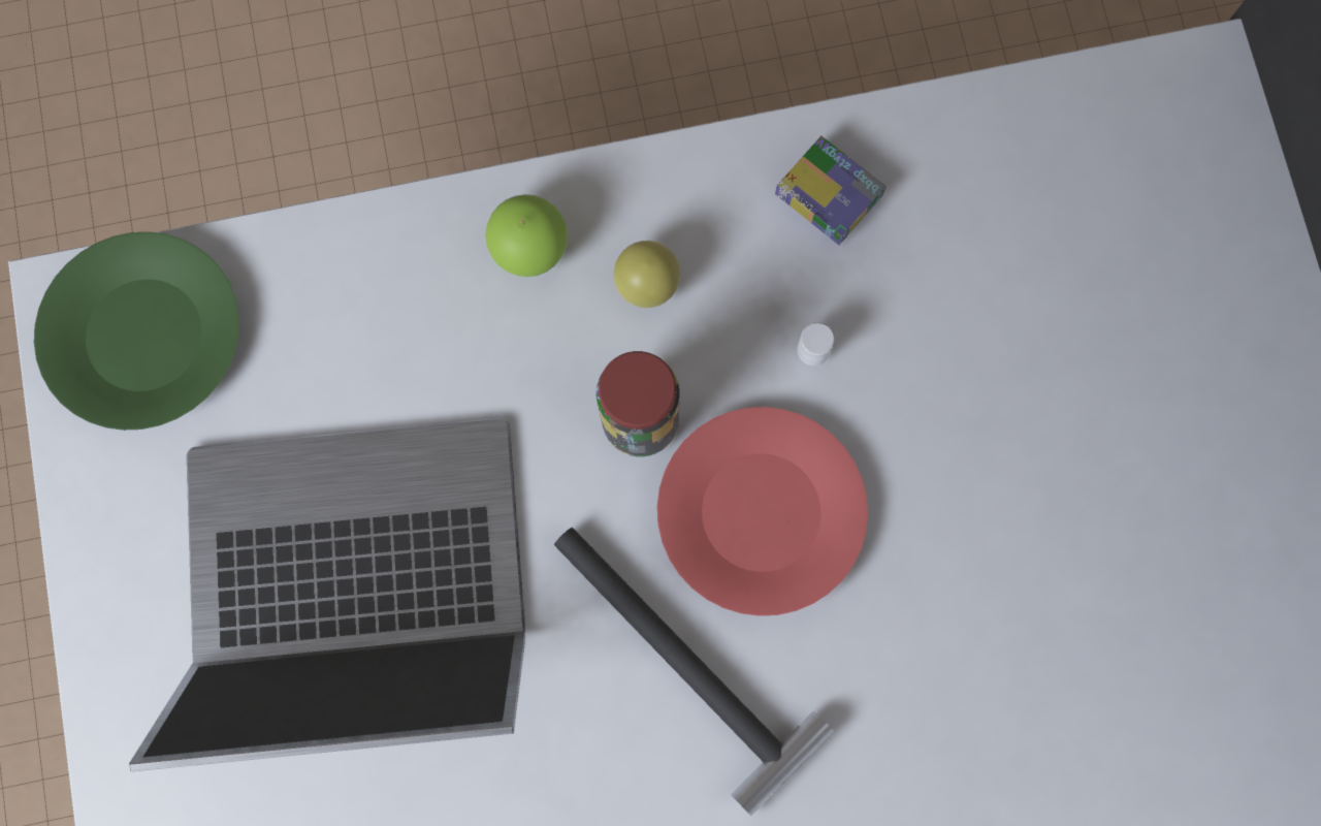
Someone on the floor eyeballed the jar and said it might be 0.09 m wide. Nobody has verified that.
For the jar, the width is 0.07 m.
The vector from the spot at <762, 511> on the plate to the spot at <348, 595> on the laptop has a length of 0.41 m.
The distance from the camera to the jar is 1.33 m.
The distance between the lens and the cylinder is 1.44 m.
